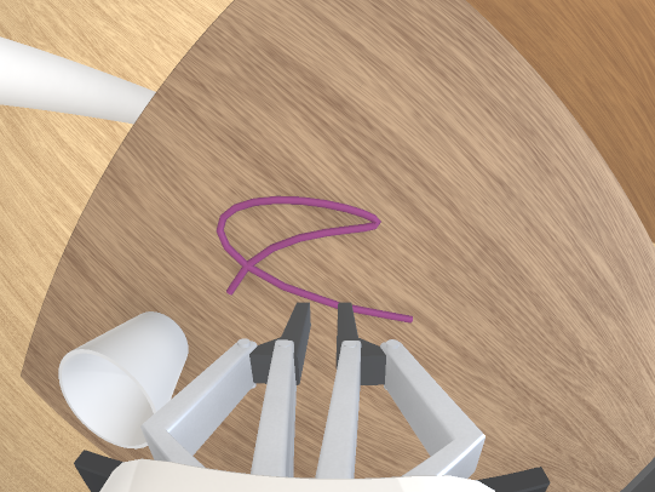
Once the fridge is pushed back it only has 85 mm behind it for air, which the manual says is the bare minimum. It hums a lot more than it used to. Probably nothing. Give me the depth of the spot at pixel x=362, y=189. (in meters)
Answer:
around 0.259 m
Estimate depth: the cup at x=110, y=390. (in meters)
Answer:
around 0.24 m
